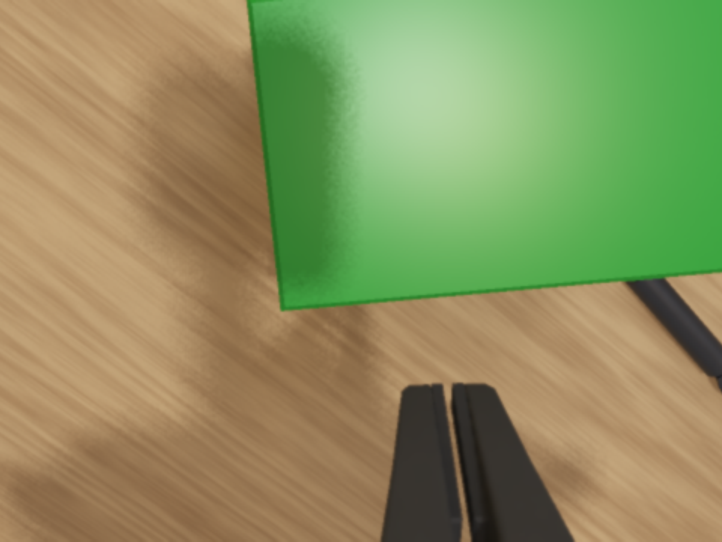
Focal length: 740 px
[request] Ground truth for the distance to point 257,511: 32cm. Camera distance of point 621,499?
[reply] Roughly 32.3cm.
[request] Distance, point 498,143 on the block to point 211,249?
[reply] Roughly 14.8cm.
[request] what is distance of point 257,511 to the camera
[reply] 32cm.
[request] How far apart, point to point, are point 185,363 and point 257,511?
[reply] Roughly 7.3cm.
